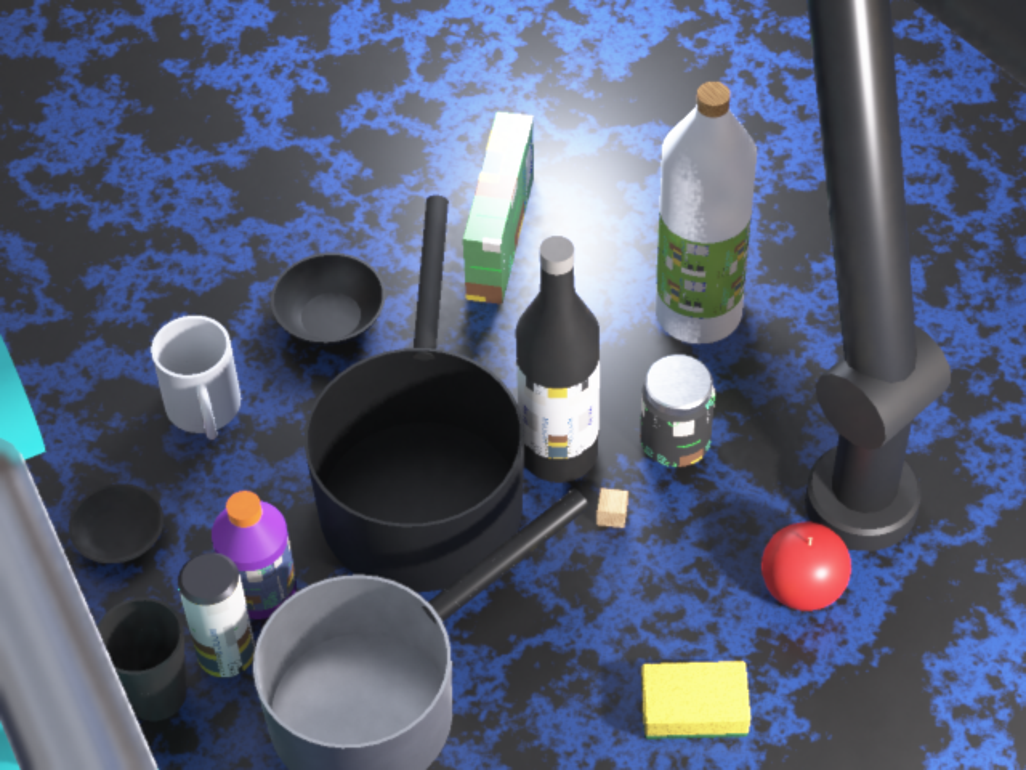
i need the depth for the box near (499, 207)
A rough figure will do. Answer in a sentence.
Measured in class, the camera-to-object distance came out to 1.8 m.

The camera is 1.8 m from the box near (499, 207).

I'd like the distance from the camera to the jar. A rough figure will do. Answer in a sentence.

The camera is 1.7 m from the jar.

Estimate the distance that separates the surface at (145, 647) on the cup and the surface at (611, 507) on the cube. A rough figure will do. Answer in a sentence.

I get 0.4 m.

